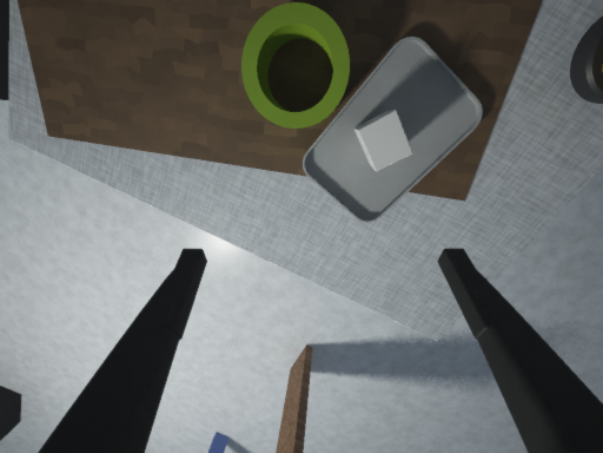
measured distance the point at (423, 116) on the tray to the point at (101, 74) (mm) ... 393
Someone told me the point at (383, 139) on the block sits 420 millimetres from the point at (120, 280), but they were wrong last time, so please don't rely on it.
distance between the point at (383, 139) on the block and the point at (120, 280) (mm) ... 1678
